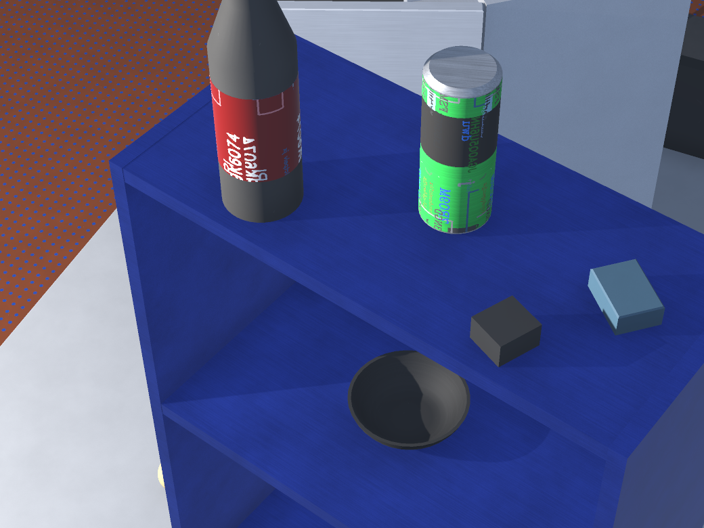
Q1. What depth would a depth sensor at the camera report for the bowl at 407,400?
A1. approximately 51.6 inches

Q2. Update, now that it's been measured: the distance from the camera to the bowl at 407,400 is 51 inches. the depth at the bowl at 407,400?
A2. 51 inches

